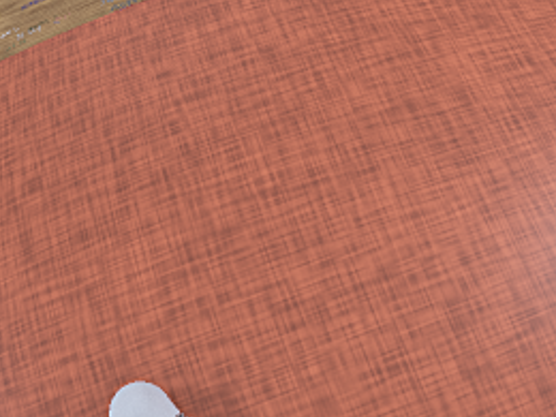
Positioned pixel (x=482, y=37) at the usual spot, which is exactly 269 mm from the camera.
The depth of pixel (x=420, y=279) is 224 mm.
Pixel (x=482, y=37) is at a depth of 269 mm.
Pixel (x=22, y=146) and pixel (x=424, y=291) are 189 mm apart.
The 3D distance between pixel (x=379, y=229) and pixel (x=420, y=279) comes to 25 mm.
